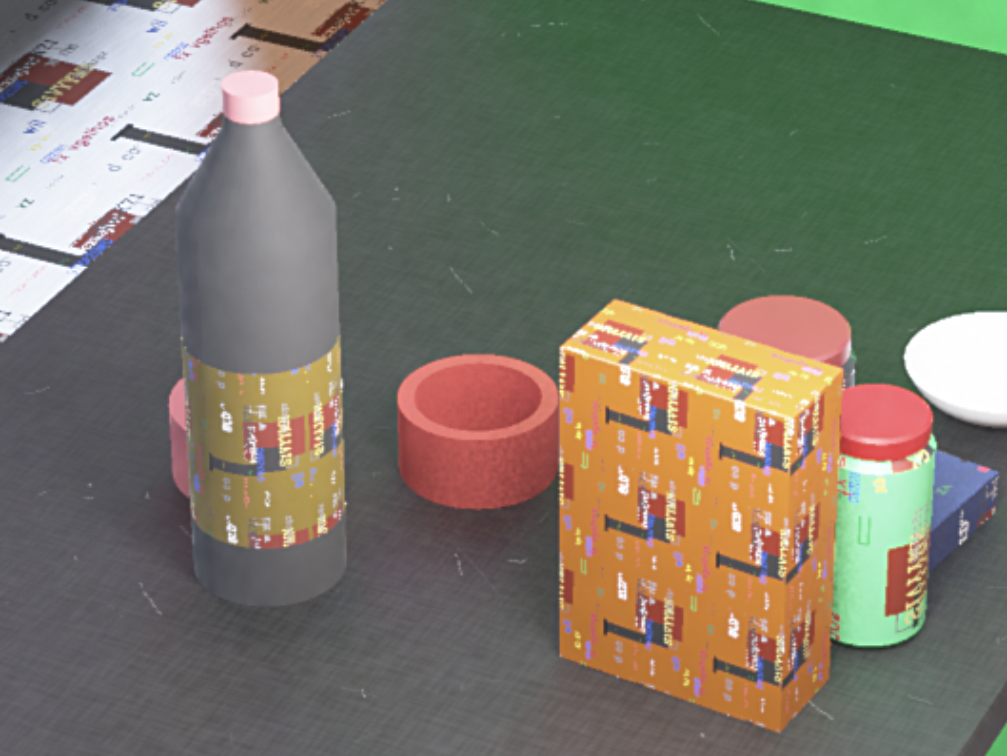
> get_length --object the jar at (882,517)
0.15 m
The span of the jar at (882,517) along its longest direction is 0.15 m.
